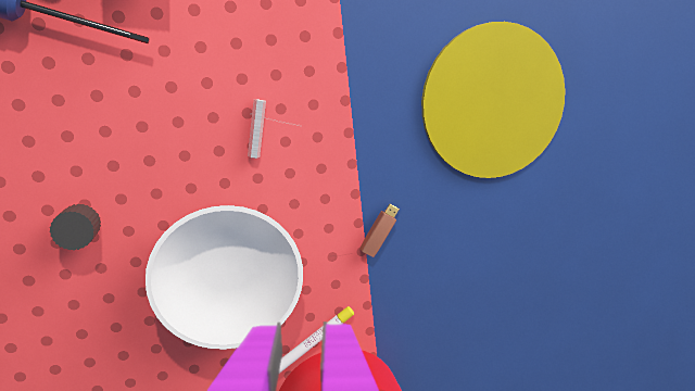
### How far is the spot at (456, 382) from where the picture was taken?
Approximately 40.1 cm.

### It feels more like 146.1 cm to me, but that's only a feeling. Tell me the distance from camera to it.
The depth is 40.1 cm.

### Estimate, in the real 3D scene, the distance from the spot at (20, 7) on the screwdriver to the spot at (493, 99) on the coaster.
28.4 cm

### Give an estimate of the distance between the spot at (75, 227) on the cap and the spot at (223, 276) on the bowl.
About 9.2 cm apart.

